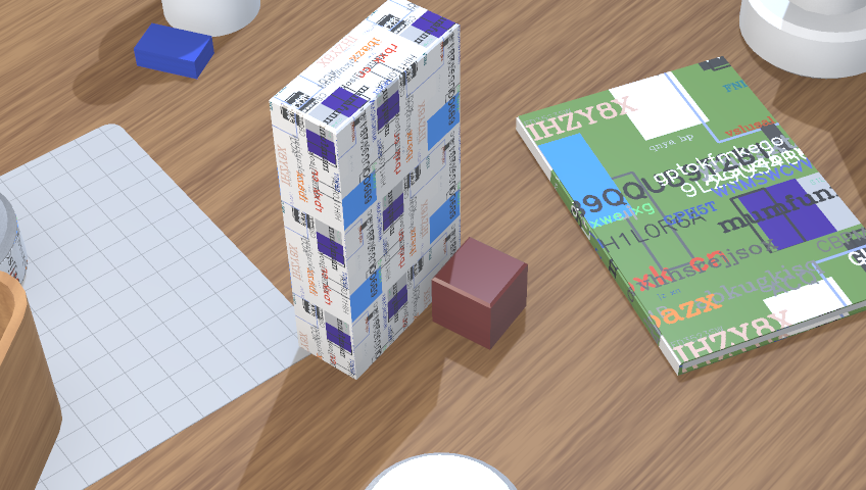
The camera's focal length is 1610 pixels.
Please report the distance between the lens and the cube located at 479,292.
0.787 metres

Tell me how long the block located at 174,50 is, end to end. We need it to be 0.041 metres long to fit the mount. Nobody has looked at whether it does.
0.043 metres

